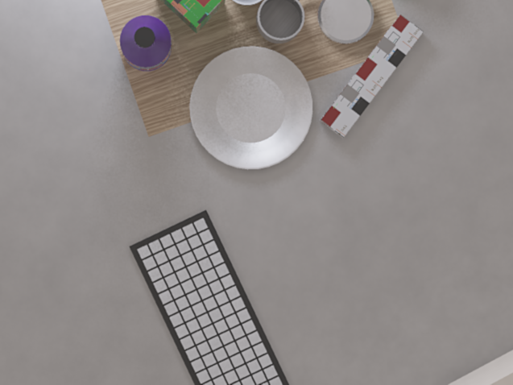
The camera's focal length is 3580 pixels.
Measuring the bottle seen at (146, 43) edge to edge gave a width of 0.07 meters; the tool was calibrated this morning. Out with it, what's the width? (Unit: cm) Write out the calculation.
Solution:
True span ≈ 7.0 cm (your figure)
Answer: 7.0 cm
